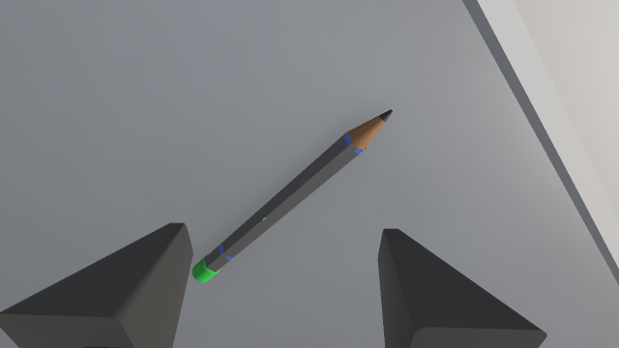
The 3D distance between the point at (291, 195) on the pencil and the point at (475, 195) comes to 73mm.
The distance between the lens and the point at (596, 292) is 183mm.
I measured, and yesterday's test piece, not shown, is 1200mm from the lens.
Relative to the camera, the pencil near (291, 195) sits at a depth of 144mm.
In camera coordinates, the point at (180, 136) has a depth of 142mm.
